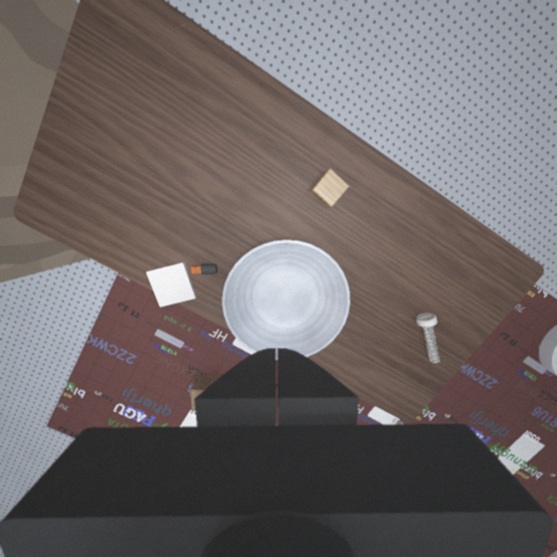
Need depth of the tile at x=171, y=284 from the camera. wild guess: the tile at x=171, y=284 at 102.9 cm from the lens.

Looks like 31.8 cm.

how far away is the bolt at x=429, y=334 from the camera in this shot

The camera is 33.1 cm from the bolt at x=429, y=334.

